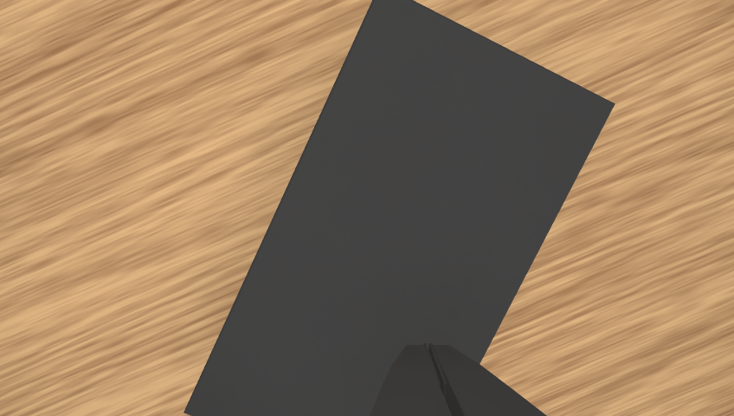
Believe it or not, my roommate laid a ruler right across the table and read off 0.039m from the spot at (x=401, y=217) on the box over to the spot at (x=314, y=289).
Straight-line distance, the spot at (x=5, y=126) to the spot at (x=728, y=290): 0.339m.
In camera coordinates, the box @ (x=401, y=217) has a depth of 0.16m.
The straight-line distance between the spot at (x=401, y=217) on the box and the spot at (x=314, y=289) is 0.039m.
